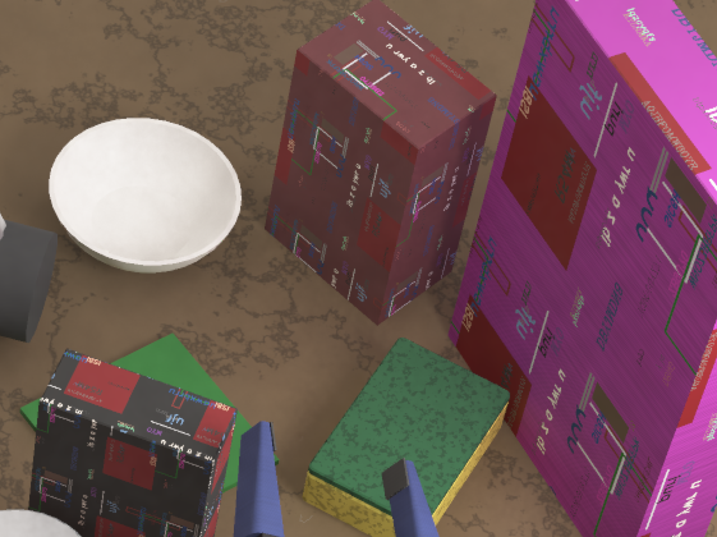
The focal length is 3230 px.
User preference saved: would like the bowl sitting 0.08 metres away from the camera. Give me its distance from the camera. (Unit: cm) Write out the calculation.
Physical size ~ 10.3 cm
Edges: (83, 132), (205, 254)
Size in the image = sqrt((205 - 83)**2 + (254 - 132)**2) = 173 px
Distance = focal length * physical size / size in the image = 3230 * 10.3 / 173 = 192.3 cm
